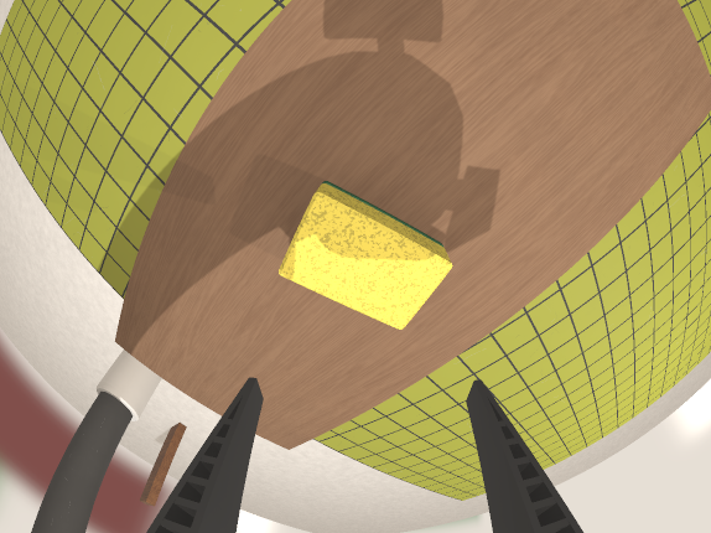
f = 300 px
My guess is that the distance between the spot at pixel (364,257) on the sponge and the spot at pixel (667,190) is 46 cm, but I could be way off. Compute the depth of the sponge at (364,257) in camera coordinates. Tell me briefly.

Around 17.3 cm.

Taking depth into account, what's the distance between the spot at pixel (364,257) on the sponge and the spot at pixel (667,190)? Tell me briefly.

roughly 28.5 cm

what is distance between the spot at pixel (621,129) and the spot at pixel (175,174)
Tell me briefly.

Somewhere around 33.6 cm.

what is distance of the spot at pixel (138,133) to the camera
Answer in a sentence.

The depth is 16.7 cm.

